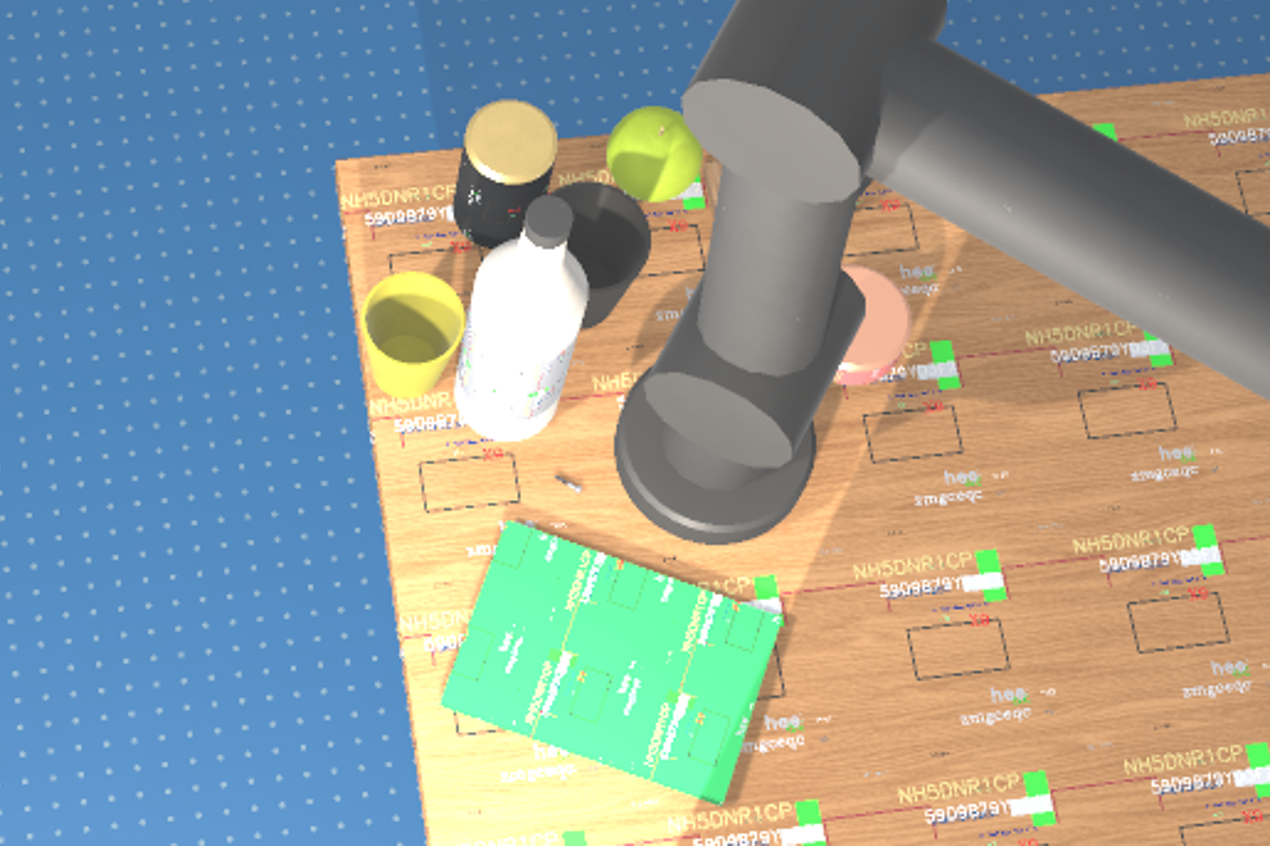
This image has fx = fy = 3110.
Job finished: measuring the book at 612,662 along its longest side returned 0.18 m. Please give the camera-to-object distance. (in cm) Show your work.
Actual size ≈ 18.0 cm (as stated)
Endpoints: (474, 613), (751, 711)
Size in pixels = √((751 - 474)² + (711 - 613)²) = 294 px
Distance from the camera = focal length × actual size / size in pixels = 3110 × 18.0 / 294 = 190.4 cm
